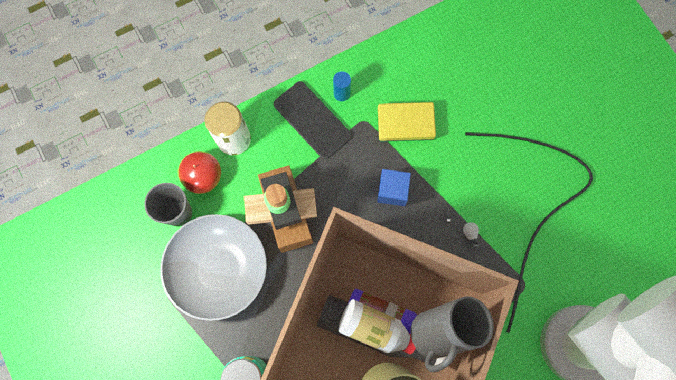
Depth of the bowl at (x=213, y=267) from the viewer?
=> It's roughly 45.9 in from the lens.
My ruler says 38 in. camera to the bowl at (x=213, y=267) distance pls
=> Using the given value, 38 in.
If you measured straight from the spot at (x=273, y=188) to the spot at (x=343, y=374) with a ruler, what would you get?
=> 11.9 in
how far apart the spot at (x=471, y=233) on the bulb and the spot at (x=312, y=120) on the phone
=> I get 12.2 in.
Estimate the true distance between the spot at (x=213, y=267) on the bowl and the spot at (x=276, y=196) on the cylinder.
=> It comes to 8 in.
